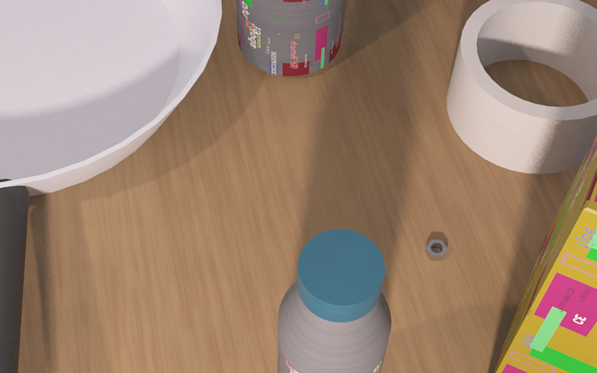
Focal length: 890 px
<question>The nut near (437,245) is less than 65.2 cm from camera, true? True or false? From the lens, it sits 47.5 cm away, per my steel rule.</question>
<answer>True</answer>
